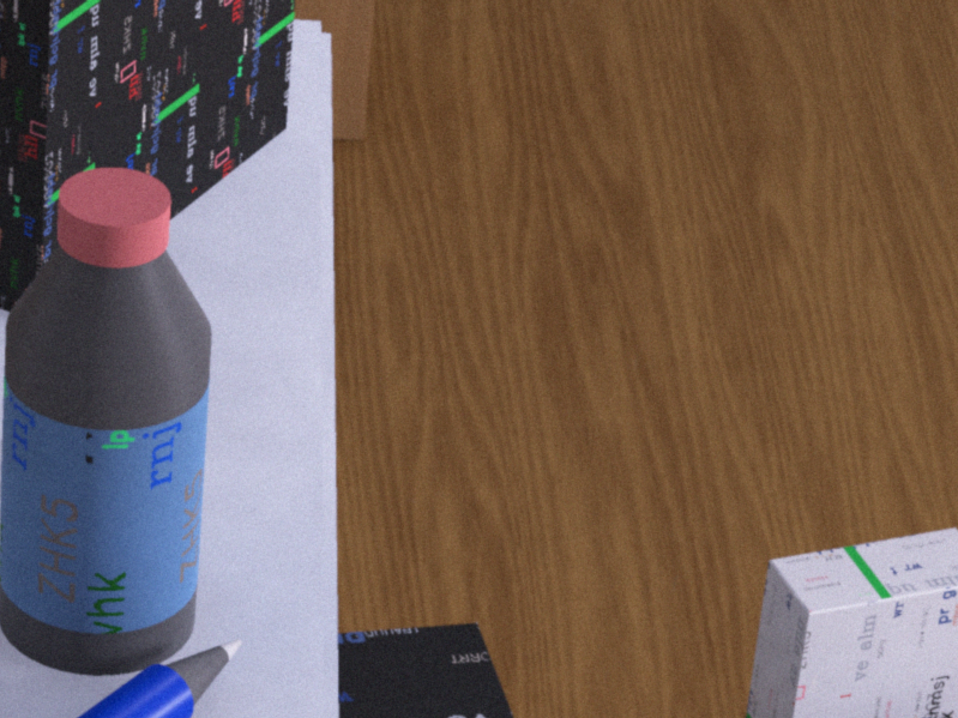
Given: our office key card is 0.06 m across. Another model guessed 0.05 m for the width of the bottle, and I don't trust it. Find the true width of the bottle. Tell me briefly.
roughly 0.06 m
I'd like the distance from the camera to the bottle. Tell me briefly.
Looks like 1.22 m.
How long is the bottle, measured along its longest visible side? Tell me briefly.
I make the bottle about 0.15 m.
